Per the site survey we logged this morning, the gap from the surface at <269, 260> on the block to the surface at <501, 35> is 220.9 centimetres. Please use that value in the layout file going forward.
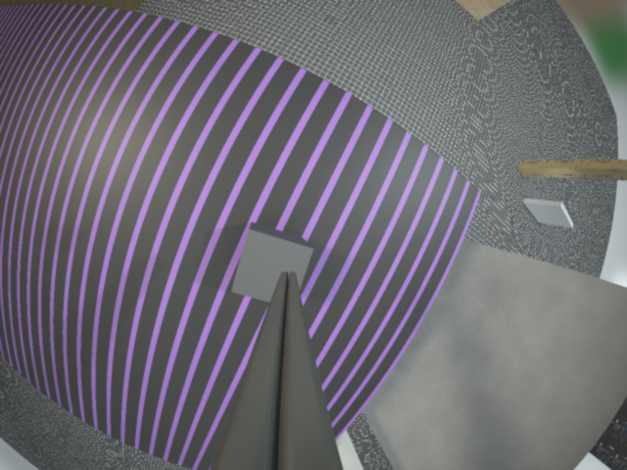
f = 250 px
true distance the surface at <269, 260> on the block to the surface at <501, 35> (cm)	220.9
